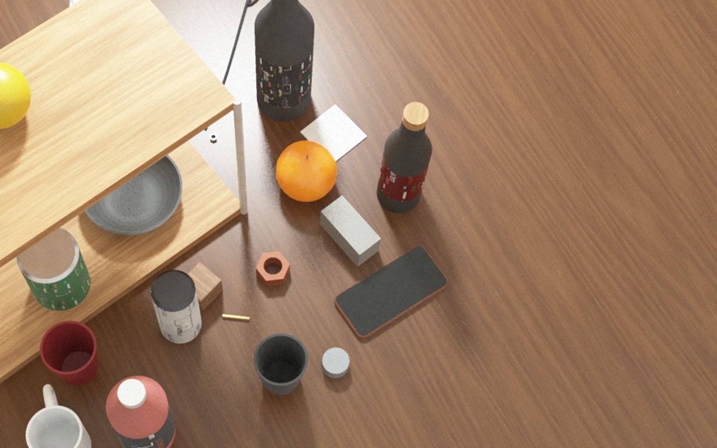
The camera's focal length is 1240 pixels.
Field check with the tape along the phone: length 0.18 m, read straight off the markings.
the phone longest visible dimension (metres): 0.18
